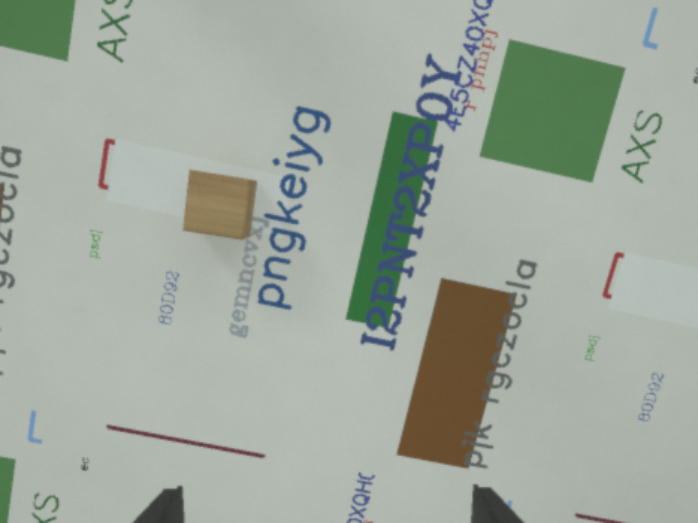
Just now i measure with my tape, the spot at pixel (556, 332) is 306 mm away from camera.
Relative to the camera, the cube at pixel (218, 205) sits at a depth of 259 mm.
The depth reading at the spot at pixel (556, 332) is 306 mm.
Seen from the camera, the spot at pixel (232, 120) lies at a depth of 283 mm.
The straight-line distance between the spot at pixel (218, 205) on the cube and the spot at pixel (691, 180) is 249 mm.
